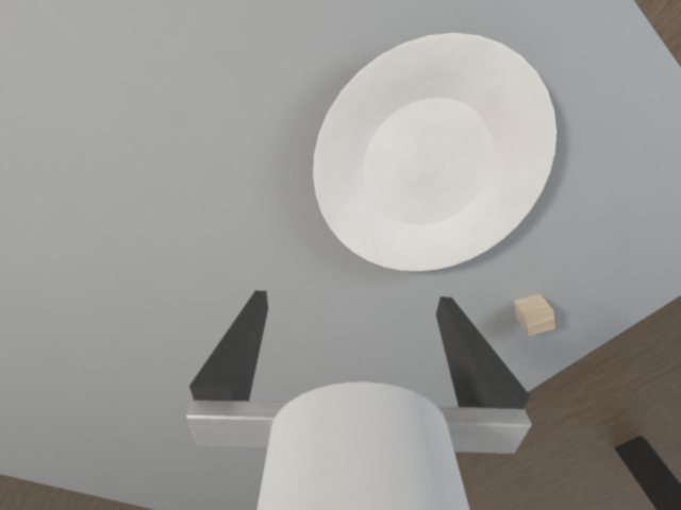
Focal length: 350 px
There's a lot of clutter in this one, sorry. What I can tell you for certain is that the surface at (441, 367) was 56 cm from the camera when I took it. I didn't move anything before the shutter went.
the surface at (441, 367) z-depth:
56 cm
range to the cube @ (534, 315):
46 cm
